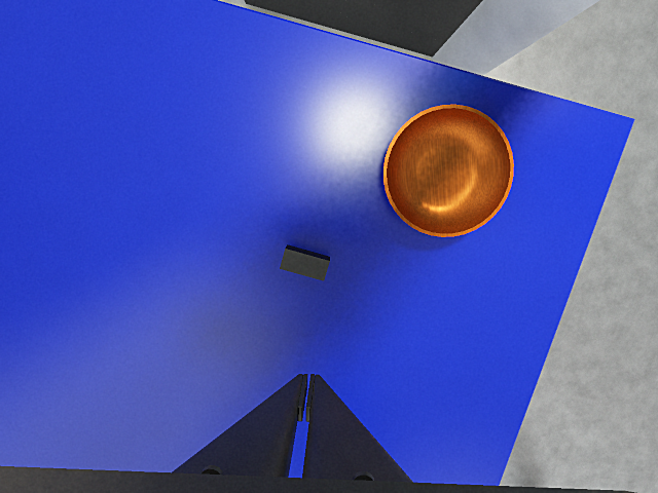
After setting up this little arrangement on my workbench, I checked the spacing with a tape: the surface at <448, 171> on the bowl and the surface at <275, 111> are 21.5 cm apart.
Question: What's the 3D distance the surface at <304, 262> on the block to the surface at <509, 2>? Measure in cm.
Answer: 49.8 cm

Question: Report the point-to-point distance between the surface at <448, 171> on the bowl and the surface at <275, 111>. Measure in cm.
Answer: Straight line: 21.5 cm.

